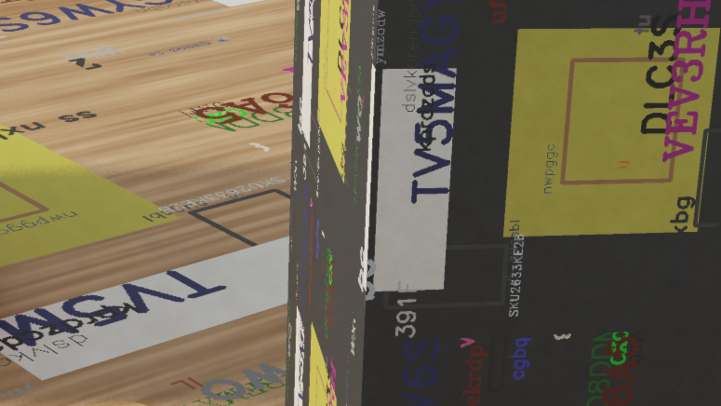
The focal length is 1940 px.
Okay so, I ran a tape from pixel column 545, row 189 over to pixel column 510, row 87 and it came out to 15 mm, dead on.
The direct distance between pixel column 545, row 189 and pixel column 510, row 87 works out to 15 mm.
